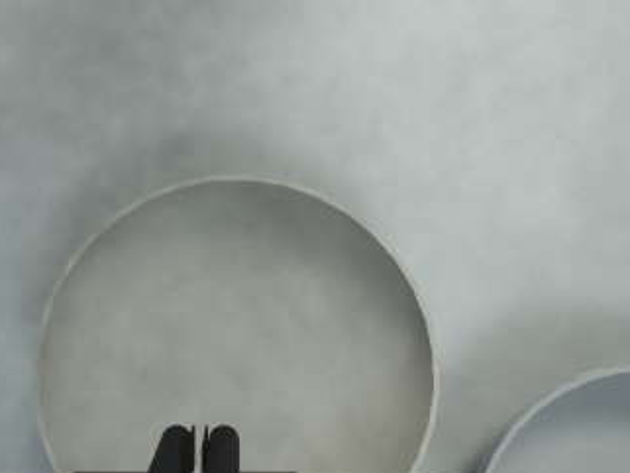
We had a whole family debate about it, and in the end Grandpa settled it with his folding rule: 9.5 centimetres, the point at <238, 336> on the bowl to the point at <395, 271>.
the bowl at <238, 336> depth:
30.8 centimetres
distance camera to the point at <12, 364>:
29.4 centimetres
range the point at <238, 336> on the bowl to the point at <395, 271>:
9.5 centimetres
